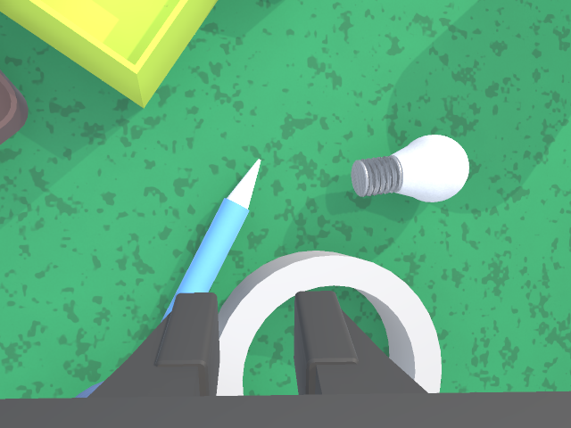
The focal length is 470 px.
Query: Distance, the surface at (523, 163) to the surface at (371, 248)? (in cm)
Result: approximately 9.3 centimetres
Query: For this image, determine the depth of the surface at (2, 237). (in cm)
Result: approximately 18.8 centimetres
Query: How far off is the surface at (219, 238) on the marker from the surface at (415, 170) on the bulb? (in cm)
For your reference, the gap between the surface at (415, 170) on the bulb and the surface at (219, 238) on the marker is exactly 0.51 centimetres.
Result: Roughly 8.9 centimetres. The 0.51 centimetres figure must have the wrong number or unit.
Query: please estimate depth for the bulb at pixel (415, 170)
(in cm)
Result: approximately 20.6 centimetres
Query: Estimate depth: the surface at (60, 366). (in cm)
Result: approximately 19.4 centimetres
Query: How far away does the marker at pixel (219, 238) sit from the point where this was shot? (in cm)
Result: approximately 19.9 centimetres
